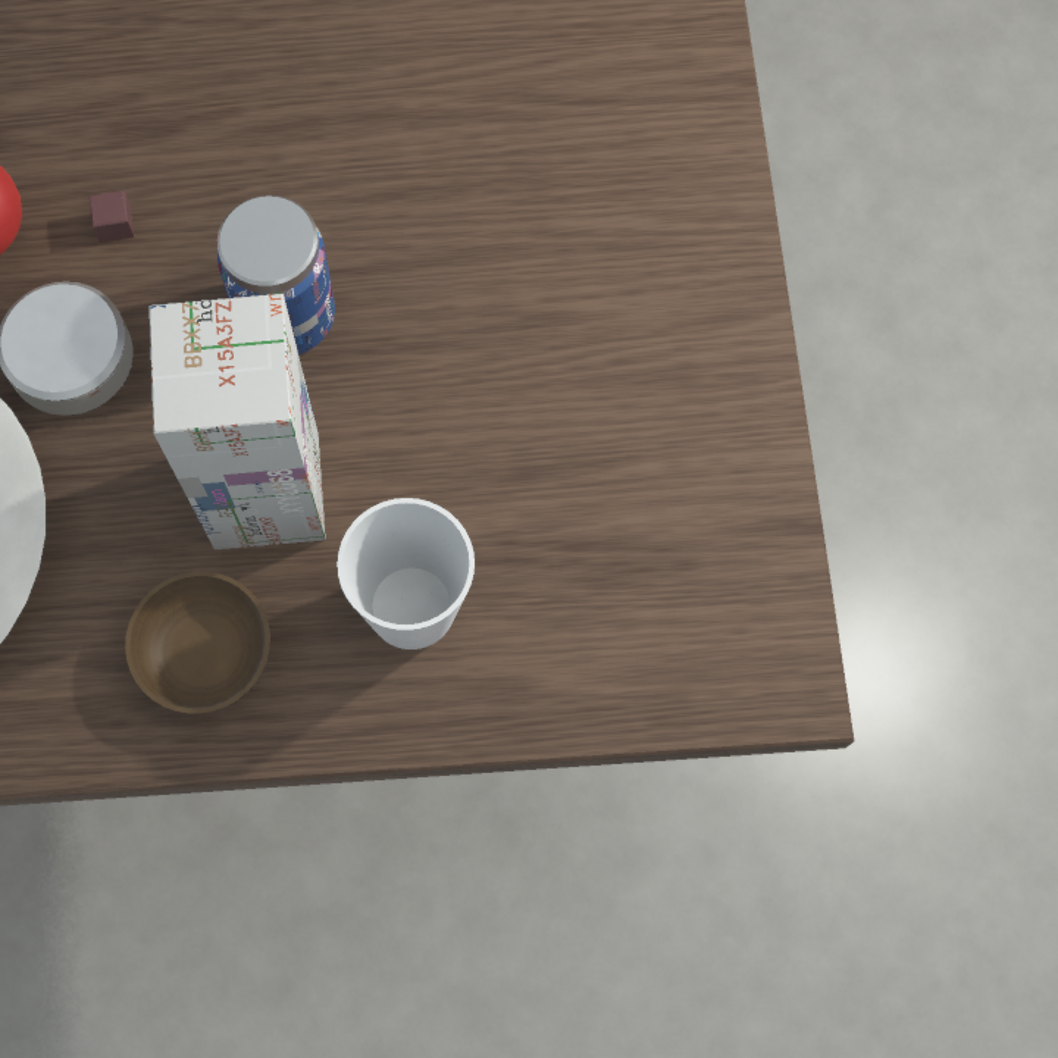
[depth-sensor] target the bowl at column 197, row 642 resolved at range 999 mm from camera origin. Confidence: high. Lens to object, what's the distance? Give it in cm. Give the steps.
Depth ≈ 99.9 cm, as given
There's nothing to calculate: the depth is 99.9 cm.
